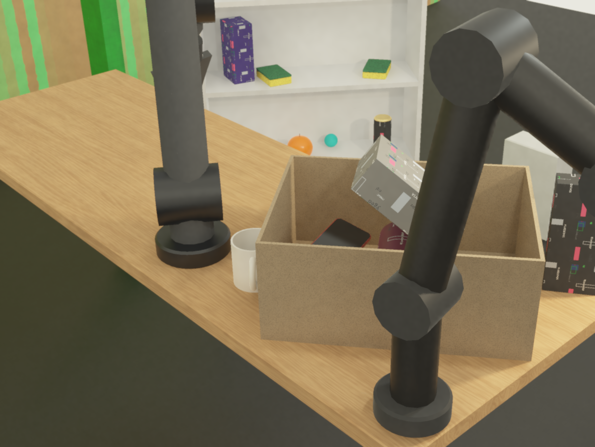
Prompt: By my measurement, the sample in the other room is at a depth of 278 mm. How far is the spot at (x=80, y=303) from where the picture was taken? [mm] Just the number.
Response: 2865

